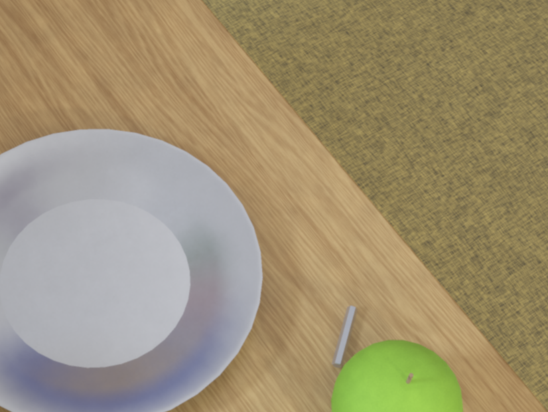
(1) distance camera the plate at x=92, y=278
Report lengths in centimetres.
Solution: Close to 80.2 cm.
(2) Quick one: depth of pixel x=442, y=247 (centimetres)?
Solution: 157.5 cm, roughly.
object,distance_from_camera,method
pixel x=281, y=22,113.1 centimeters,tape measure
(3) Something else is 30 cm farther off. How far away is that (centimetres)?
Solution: That would be 143.1 cm.
